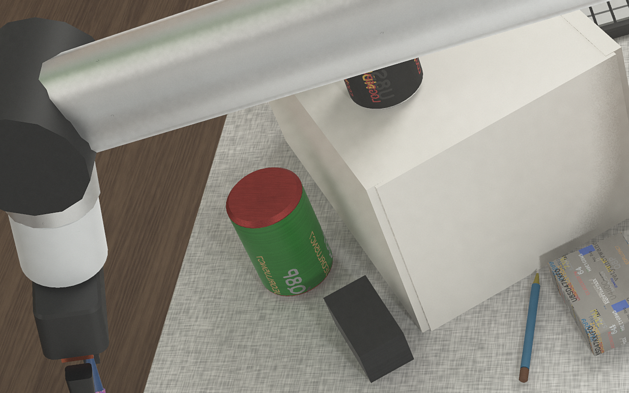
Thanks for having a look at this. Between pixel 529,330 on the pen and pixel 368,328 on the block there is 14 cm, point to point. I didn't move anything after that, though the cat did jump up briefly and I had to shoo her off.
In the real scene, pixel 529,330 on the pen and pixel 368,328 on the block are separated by 14 cm, point to point.
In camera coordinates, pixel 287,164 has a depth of 144 cm.
